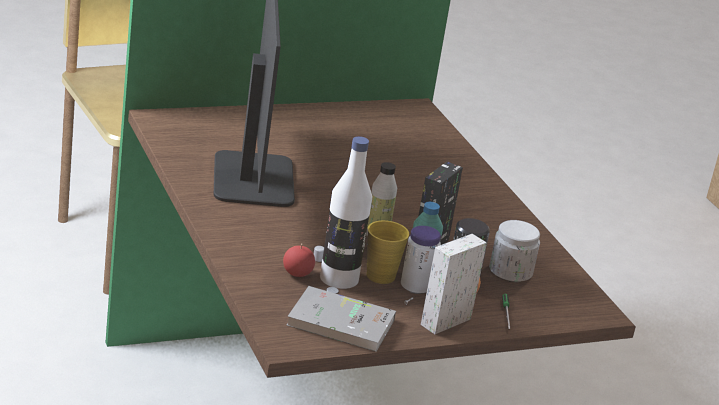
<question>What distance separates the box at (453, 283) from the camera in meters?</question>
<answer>2.85 metres</answer>
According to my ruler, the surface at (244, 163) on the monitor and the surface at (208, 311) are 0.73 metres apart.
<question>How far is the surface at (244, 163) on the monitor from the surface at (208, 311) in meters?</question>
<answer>0.73 metres</answer>
